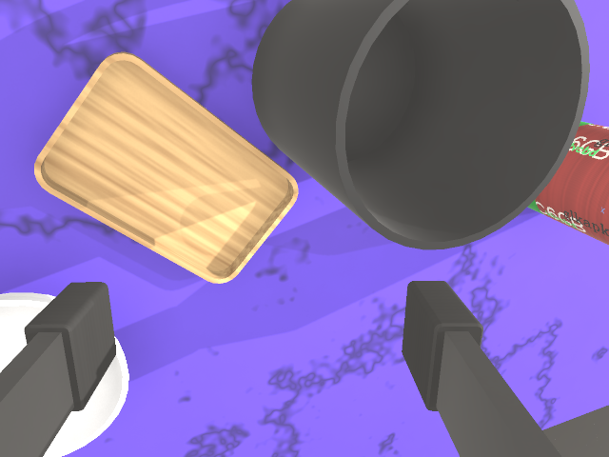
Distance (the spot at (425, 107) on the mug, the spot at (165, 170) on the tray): 0.132 metres
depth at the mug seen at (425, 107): 0.232 metres
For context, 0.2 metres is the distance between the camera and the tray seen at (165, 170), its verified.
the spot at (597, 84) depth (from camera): 0.265 metres
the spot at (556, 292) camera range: 0.327 metres
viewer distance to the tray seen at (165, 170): 0.2 metres
